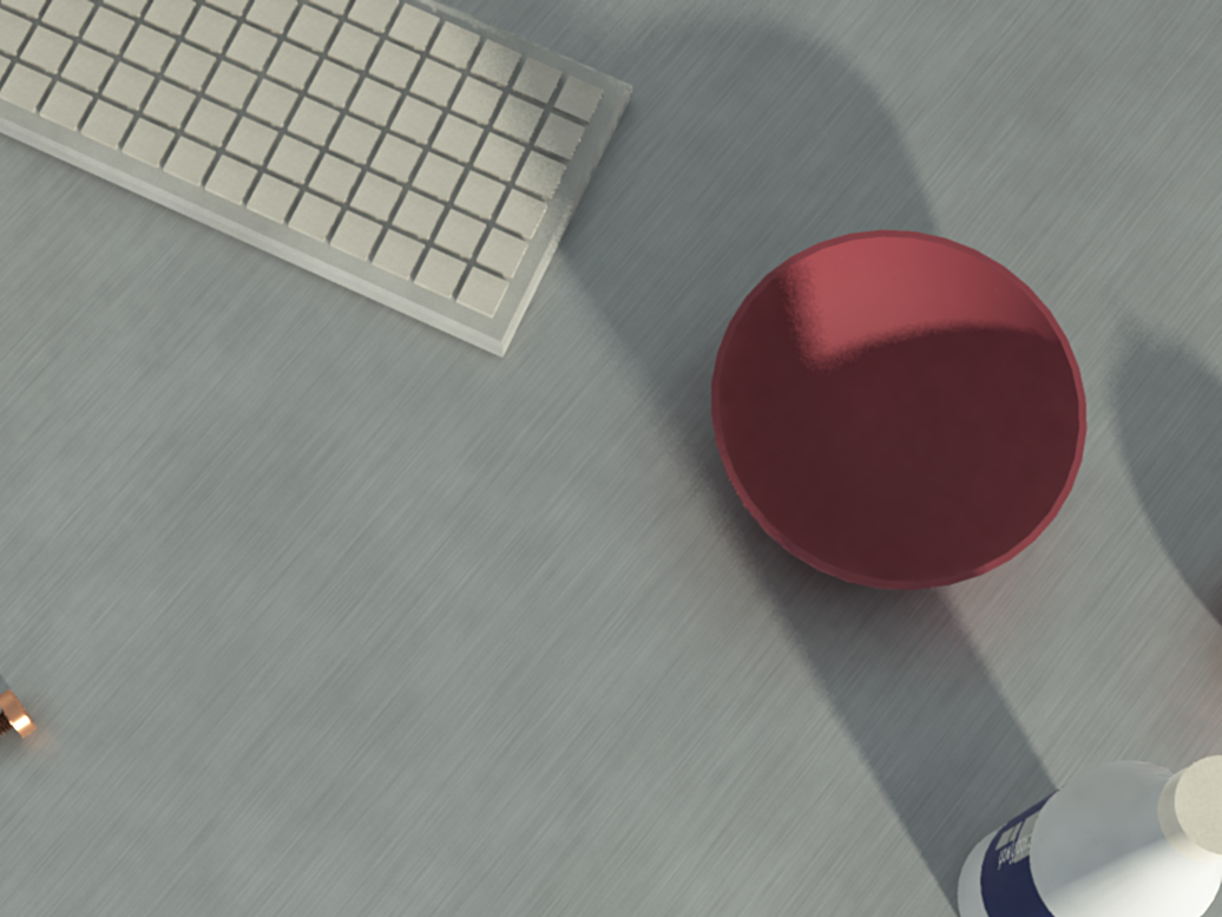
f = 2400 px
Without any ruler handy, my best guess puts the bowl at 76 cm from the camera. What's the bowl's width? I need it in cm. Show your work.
Distance ≈ 93.6 cm
Endpoints: (711, 410), (1085, 410)
Apparent size = 1085 − 711 = 374 px
True size = distance × apparent size ÷ focal length = 93.6 × 374 ÷ 2400 = 14.6 cm
